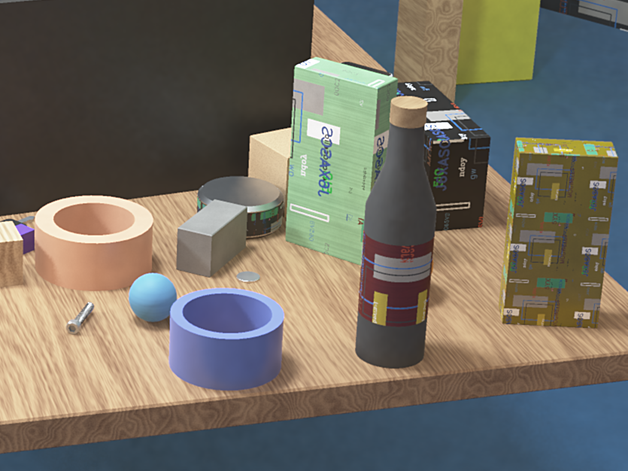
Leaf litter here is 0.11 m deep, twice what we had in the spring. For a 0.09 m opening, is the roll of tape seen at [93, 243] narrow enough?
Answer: no
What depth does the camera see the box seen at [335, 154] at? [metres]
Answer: 1.83 m
